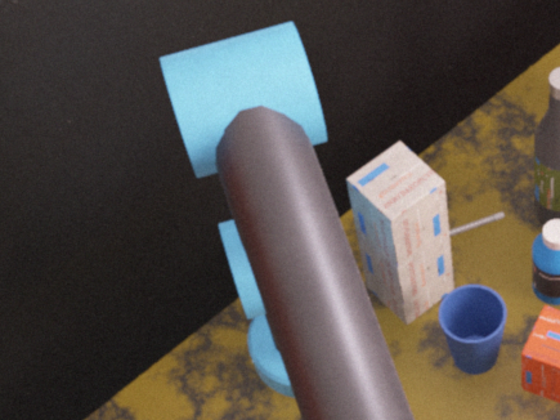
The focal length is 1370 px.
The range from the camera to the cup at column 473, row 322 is 1.5 m.
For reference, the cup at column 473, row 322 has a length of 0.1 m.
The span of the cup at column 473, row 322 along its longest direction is 0.1 m.
